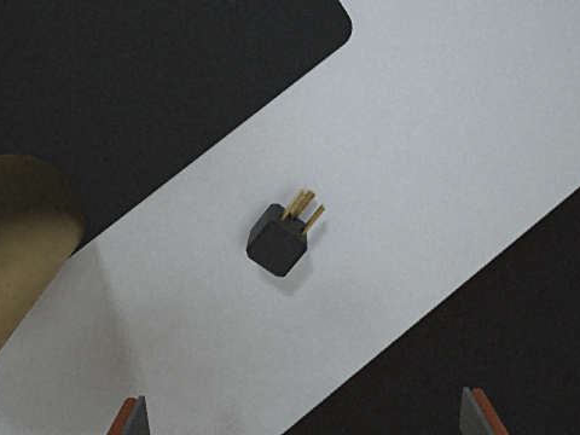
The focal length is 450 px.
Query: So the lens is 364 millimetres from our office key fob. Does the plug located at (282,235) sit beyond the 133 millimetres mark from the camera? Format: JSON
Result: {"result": true}
